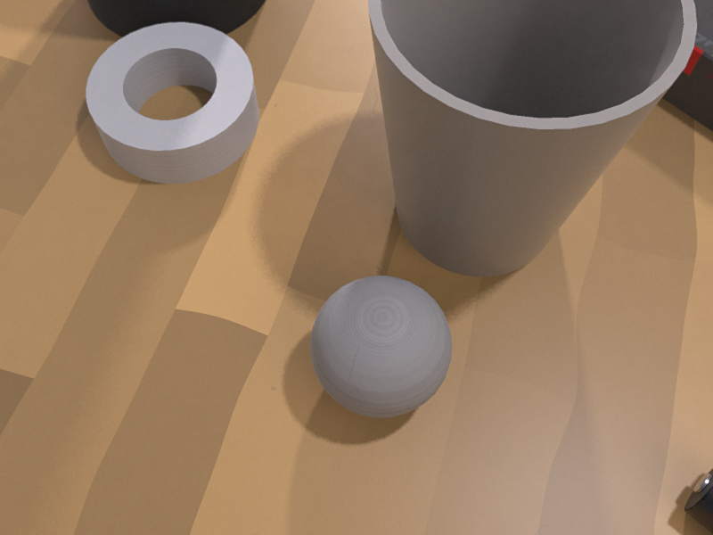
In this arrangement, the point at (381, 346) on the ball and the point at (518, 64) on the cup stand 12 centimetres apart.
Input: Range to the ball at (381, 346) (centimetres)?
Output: The depth is 22.7 cm.
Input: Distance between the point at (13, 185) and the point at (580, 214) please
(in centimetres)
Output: 22.6 cm
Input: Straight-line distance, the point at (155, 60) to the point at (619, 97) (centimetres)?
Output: 18.4 cm
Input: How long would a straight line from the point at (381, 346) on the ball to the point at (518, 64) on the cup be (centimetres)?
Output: 12 cm, as you mentioned.
